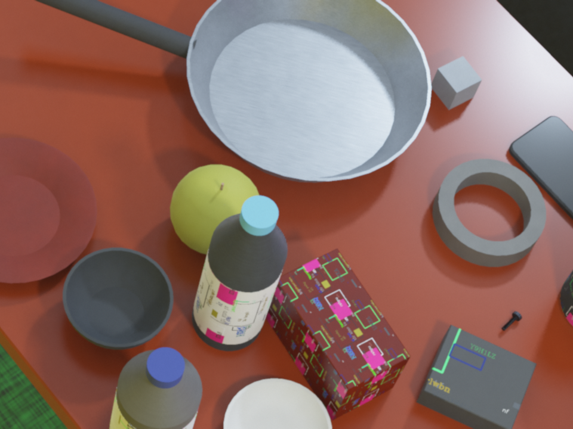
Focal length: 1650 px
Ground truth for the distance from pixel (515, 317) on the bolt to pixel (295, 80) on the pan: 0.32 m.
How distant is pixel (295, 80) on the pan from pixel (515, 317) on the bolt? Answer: I get 0.32 m.
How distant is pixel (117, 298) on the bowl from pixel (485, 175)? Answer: It comes to 0.38 m.
